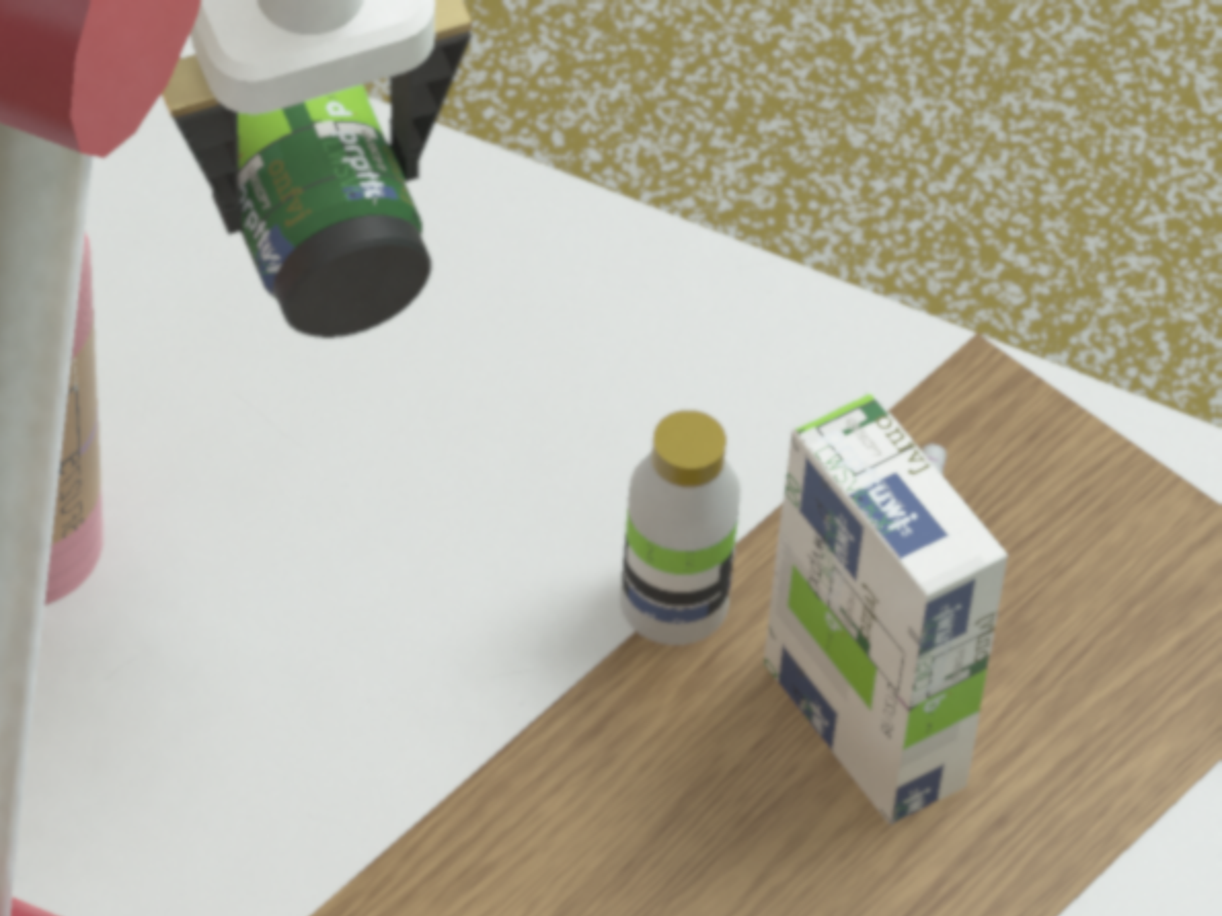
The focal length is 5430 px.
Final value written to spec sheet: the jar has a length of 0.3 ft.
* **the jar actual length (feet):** 0.3
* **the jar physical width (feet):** 0.2
